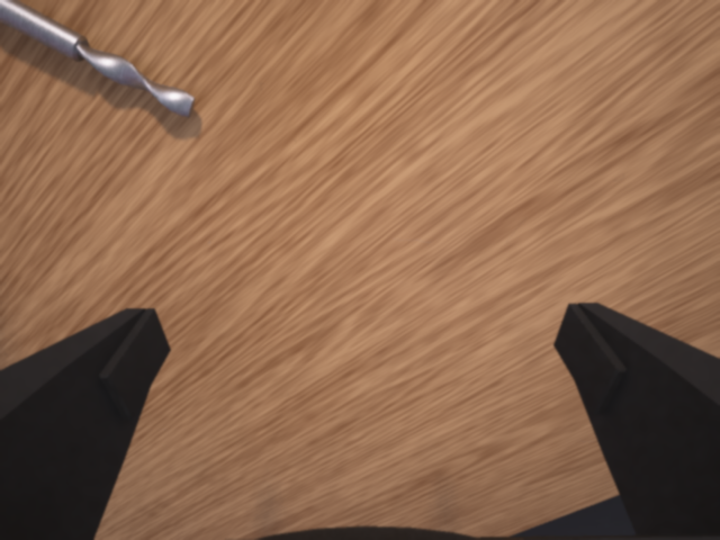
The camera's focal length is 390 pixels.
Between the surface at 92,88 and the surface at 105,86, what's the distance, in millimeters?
approx. 6 mm
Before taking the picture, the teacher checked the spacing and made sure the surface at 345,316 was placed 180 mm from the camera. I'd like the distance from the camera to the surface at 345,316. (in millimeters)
180 mm
